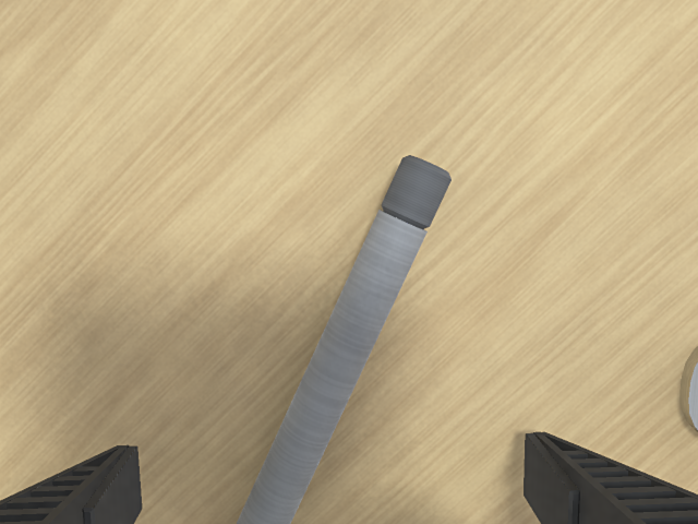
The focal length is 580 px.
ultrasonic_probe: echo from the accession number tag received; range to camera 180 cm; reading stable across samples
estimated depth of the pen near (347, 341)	11.2 cm.
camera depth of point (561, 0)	11.3 cm.
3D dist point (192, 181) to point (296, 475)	6.3 cm.
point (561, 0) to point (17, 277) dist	12.3 cm.
